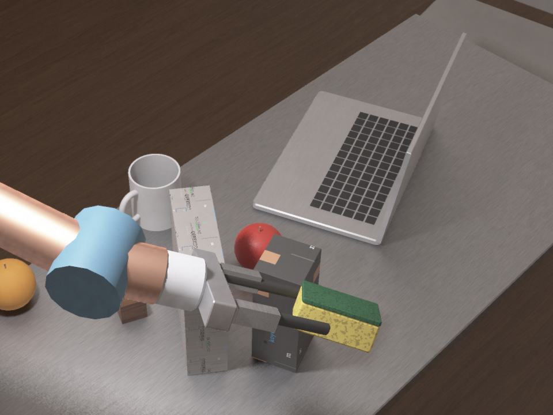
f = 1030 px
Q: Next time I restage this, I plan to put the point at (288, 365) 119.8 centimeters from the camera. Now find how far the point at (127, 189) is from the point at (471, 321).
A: about 148.8 centimeters
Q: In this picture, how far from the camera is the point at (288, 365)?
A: about 146.8 centimeters
